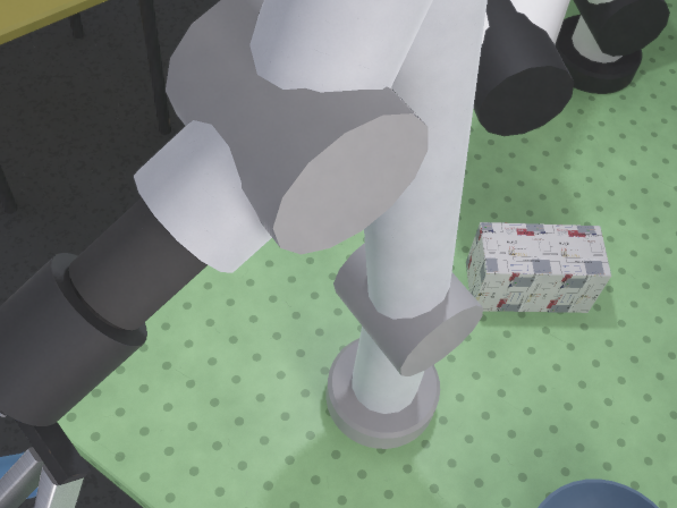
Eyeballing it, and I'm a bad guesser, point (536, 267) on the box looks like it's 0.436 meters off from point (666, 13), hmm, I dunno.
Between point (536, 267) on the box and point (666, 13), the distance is 0.394 meters.
